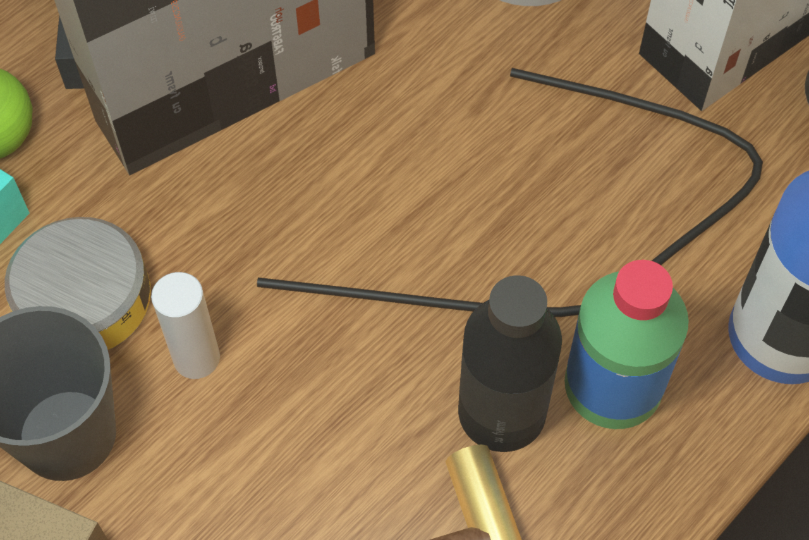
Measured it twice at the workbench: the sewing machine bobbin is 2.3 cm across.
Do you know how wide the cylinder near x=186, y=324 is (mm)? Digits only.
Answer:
28
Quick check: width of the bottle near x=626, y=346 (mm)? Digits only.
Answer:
58
